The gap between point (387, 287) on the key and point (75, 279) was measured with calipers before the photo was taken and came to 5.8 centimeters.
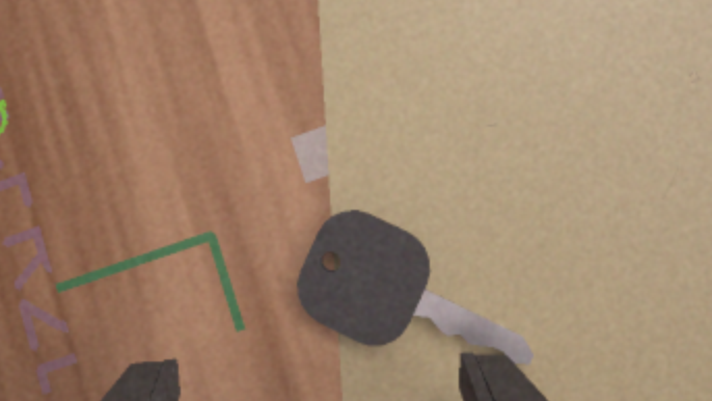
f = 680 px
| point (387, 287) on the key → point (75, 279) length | 5.8 centimeters |
